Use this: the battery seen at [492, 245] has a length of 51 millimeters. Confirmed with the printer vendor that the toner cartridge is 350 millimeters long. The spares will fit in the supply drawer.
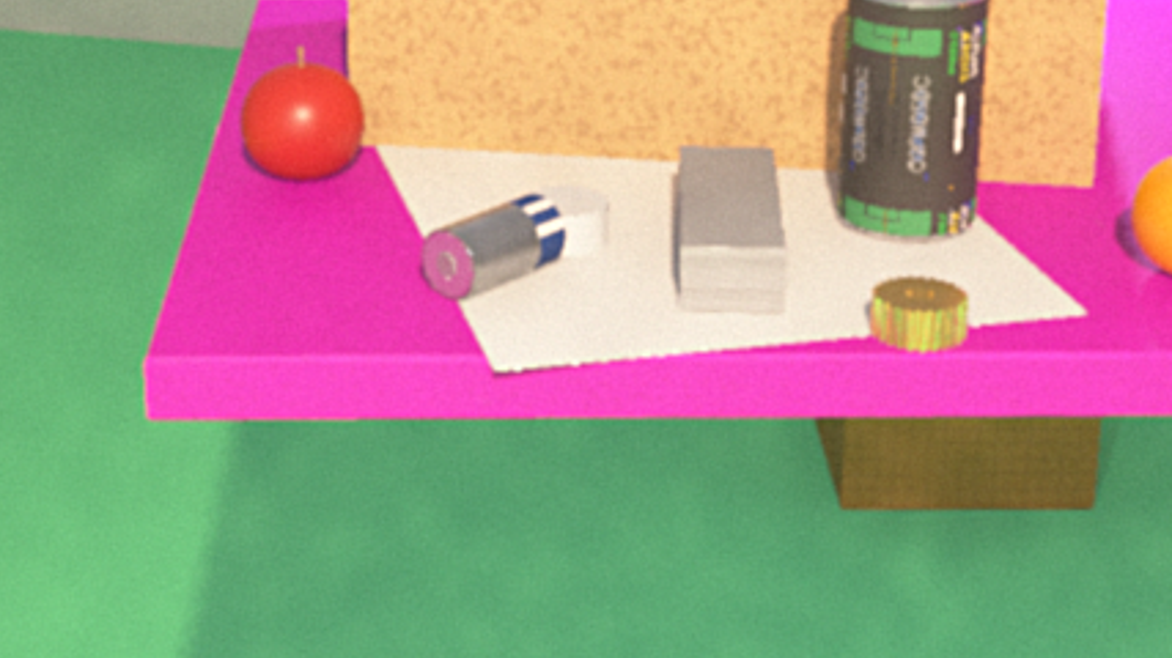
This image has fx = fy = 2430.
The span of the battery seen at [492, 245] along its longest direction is 51 millimeters.
